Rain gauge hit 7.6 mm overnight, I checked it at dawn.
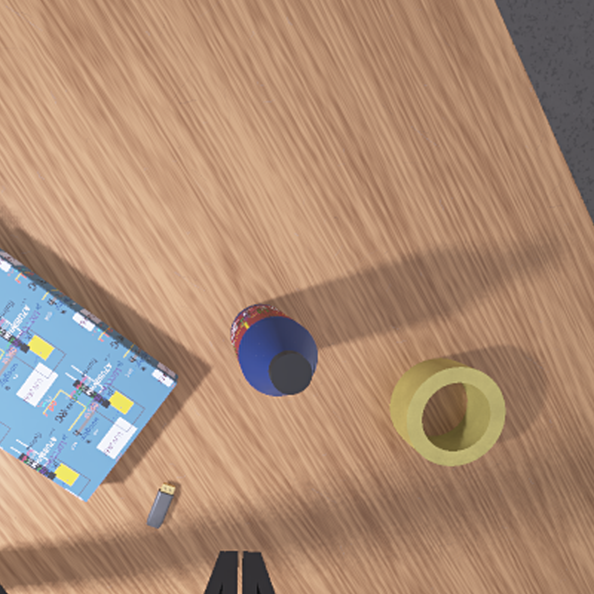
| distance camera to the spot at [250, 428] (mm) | 555 |
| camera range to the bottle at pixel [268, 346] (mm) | 385 |
